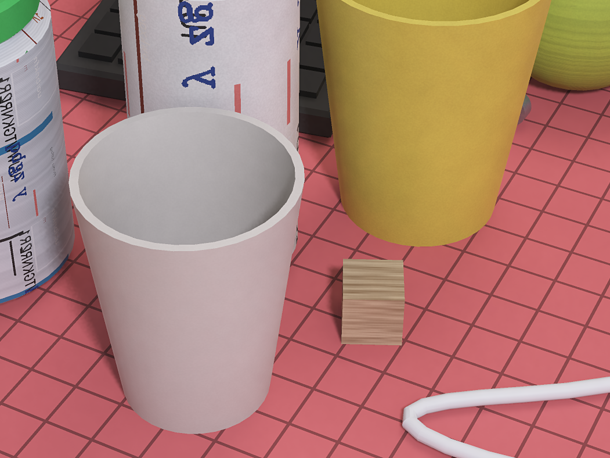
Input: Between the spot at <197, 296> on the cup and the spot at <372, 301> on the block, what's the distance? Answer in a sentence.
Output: I get 95 mm.
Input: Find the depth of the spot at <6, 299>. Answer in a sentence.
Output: It's about 588 mm away.
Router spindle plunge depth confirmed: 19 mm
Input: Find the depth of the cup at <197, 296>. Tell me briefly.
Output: Maybe 493 mm.
